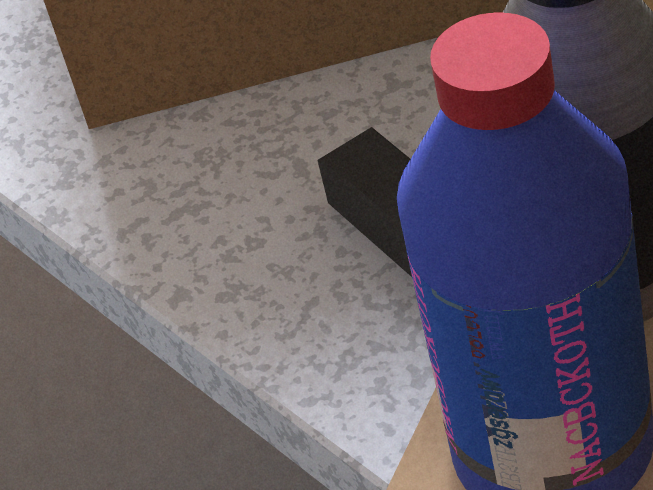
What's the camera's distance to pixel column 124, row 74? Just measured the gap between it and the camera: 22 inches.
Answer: 22 inches
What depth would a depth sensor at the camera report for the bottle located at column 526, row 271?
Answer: 15.5 inches
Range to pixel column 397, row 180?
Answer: 20 inches
